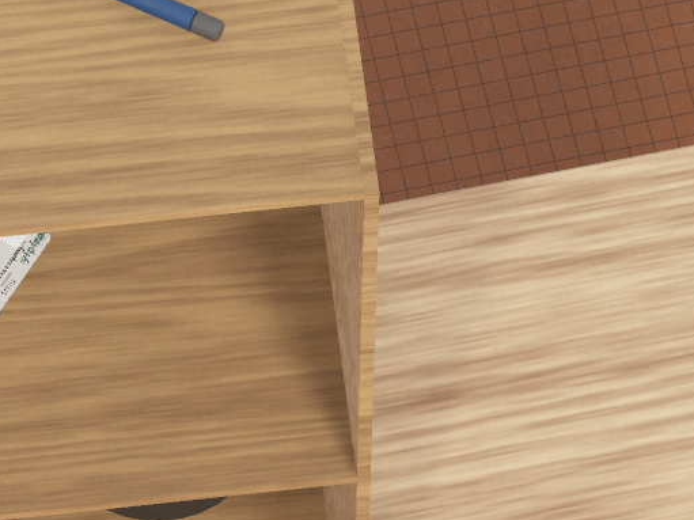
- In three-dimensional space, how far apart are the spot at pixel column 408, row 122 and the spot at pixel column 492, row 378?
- 0.91 m
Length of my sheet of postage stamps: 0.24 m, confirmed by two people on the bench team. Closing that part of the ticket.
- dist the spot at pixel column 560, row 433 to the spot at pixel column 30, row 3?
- 0.6 m
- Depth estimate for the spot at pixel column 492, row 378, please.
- 2.6 m
